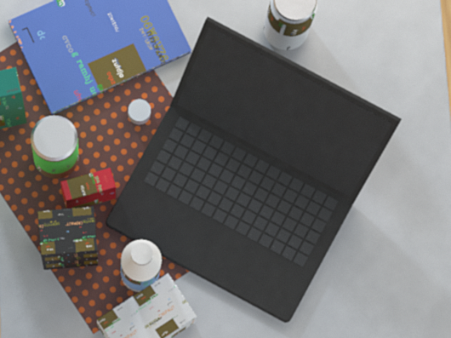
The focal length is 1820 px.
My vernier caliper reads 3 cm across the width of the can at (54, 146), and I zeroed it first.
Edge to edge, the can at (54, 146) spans 3 cm.
